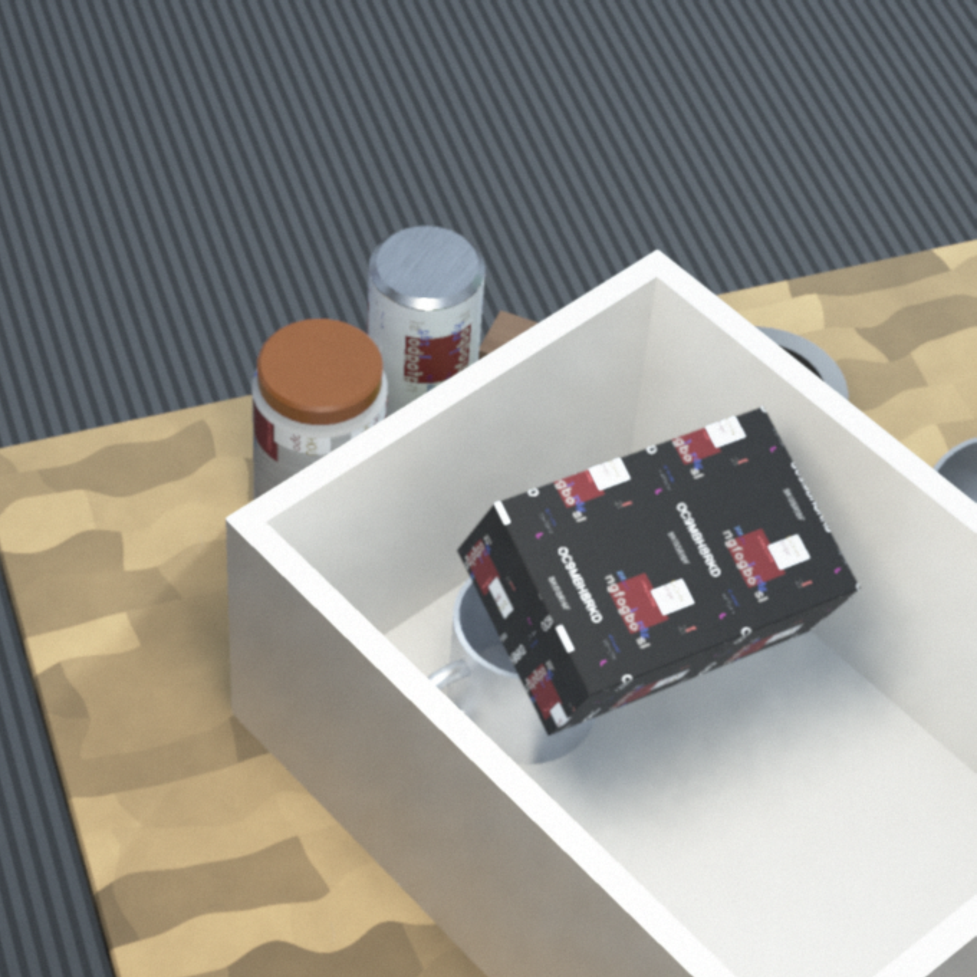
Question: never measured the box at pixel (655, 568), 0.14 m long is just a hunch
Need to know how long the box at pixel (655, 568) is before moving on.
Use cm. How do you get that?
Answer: Distance from the camera ≈ 137.9 cm
Endpoints: (496, 629), (814, 502)
Span in the image = √((814 − 496)² + (629 − 502)²) = 342 px
Focal length ≈ 2730 px
True span = distance from the camera × span in the image ÷ focal length = 137.9 × 342 ÷ 2730 = 17.3 cm
